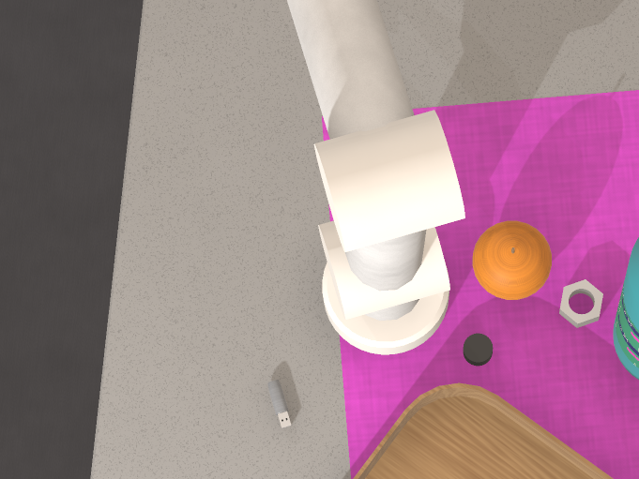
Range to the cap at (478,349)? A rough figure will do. ~9 feet
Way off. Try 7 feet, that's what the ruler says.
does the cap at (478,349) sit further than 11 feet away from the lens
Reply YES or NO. NO
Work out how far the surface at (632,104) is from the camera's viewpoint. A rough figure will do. ~7 feet
